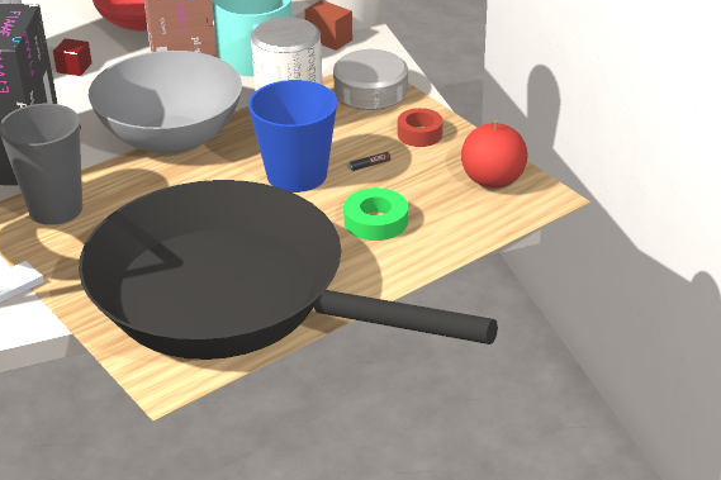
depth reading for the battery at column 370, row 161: 145.3 cm
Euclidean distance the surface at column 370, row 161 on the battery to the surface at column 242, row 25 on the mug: 24.8 cm
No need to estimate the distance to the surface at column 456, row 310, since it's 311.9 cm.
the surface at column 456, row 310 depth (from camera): 311.9 cm
